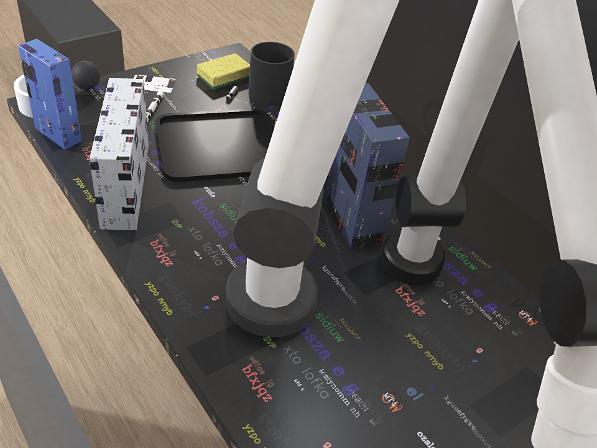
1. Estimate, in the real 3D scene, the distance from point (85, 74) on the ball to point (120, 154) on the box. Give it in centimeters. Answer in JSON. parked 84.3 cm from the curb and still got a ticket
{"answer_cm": 41.2}
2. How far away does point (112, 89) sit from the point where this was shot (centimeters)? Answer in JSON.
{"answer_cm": 110.1}
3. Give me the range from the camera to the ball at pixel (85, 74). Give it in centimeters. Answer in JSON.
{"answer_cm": 130.8}
